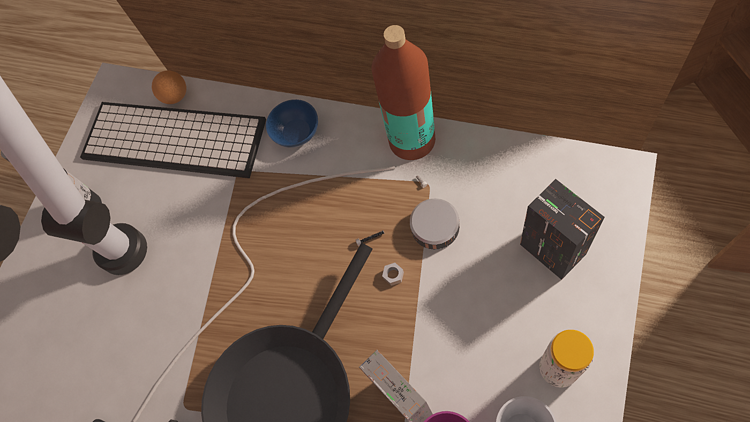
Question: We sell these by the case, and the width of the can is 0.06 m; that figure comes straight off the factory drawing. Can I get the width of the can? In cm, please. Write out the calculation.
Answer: True size = 6.0 cm (as stated)
No estimate is needed, so the answer is 6.0 cm.
